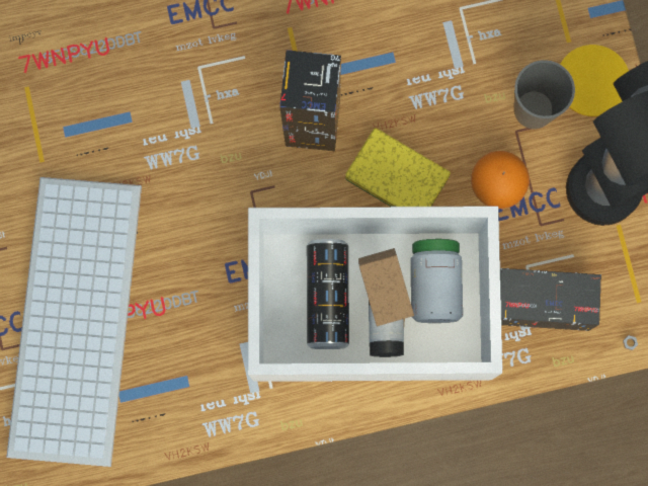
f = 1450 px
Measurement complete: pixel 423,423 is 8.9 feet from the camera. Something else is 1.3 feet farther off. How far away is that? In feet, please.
10.2 feet
